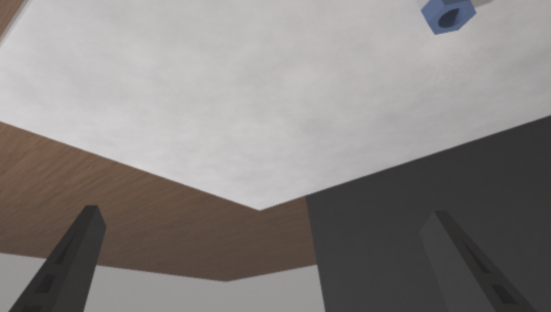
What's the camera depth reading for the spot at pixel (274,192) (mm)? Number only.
657

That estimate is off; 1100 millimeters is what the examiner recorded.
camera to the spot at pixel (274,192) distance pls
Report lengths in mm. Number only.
1100

